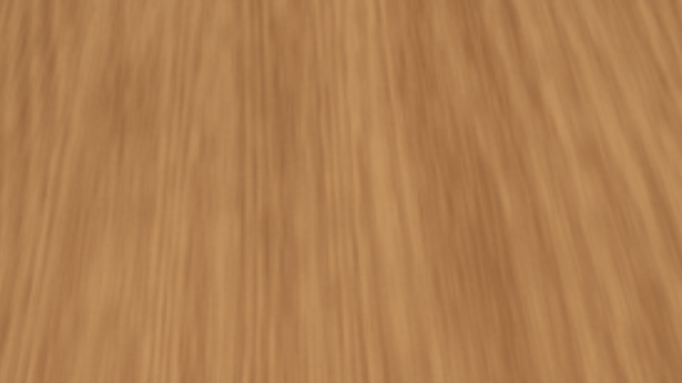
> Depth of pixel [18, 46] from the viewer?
Its depth is about 11.1 inches.
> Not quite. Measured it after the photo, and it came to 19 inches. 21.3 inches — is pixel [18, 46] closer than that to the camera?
Yes.
